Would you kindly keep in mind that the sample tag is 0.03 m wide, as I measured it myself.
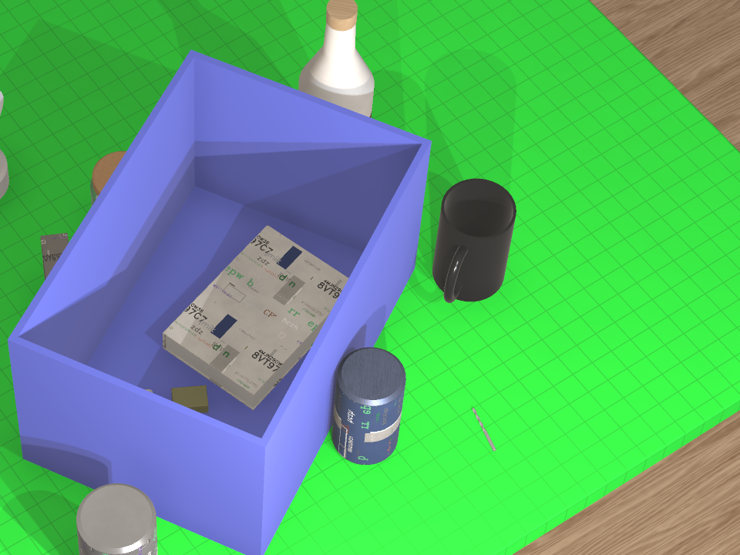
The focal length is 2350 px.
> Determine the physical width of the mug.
0.07 m.
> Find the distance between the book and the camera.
2.39 m.
